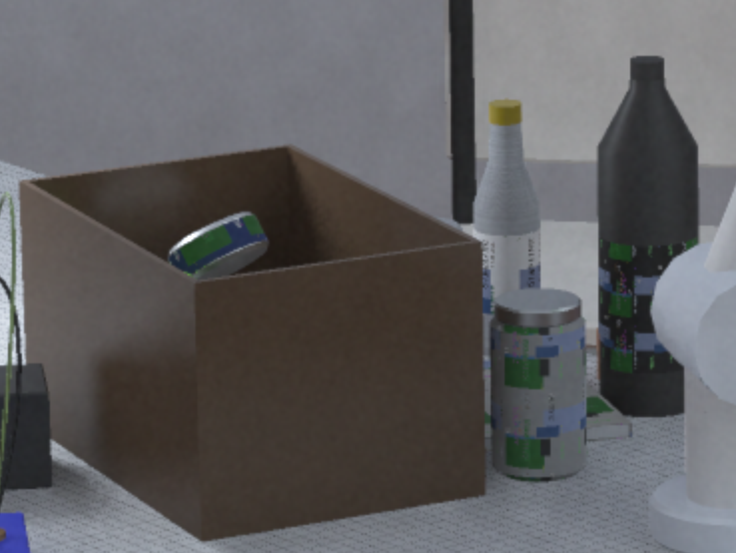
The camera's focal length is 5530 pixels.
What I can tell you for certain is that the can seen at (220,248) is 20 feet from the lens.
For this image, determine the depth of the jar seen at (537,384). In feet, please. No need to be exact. 19 feet from the camera.
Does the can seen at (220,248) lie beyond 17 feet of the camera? yes
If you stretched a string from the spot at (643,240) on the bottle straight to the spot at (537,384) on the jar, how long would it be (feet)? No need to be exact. I get 1 foot.
